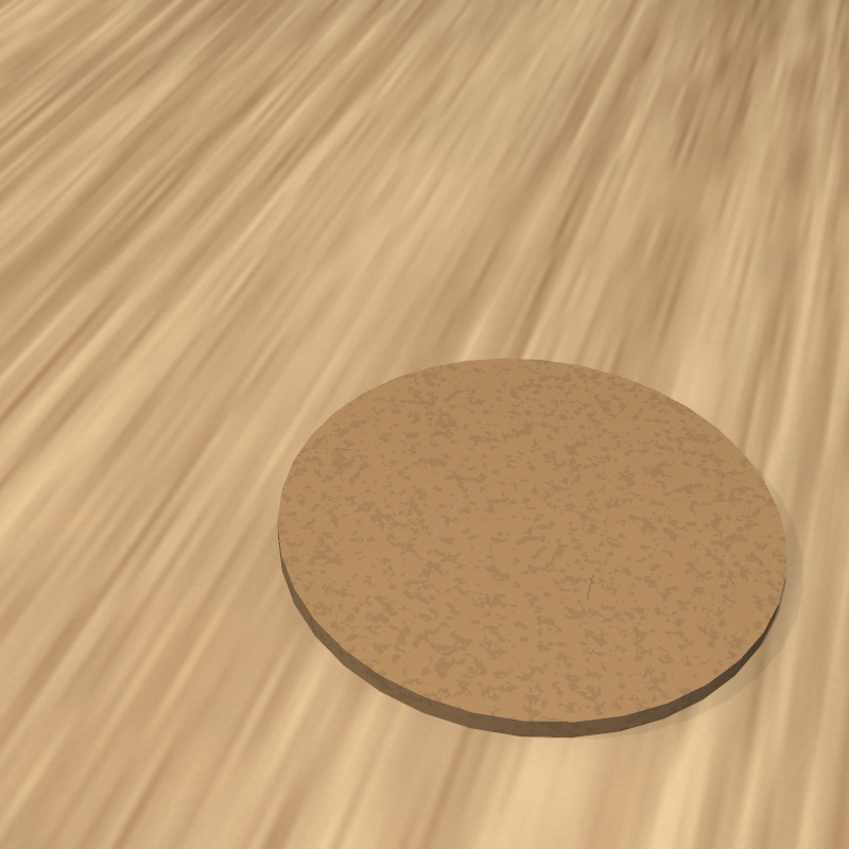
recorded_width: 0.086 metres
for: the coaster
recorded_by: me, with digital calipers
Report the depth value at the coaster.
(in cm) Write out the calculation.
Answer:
Real size = 8.6 cm (as stated)
Edges: (279, 509), (782, 586)
Apparent size = √((782 − 279)² + (586 − 509)²) = 509 px
Focal length ≈ 1370 px
Distance = focal length × real size / apparent size = 1370 × 8.6 / 509 = 23.1 cm
